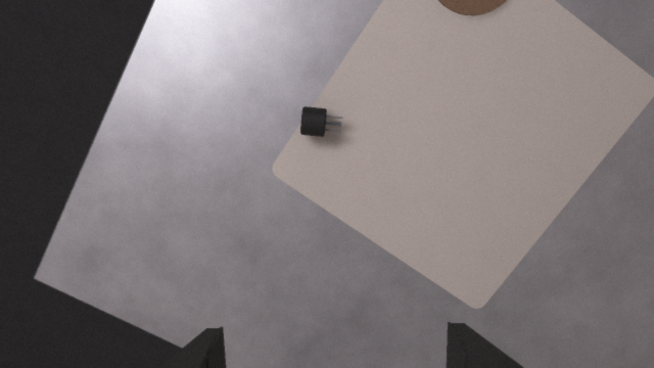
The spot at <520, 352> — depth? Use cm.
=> around 49.3 centimetres
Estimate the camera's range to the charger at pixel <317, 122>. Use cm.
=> around 40.9 centimetres
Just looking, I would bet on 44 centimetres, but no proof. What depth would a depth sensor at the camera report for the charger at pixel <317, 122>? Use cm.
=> around 40.9 centimetres
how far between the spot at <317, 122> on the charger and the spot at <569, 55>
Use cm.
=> around 25.6 centimetres
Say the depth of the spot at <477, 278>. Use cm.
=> around 47.5 centimetres
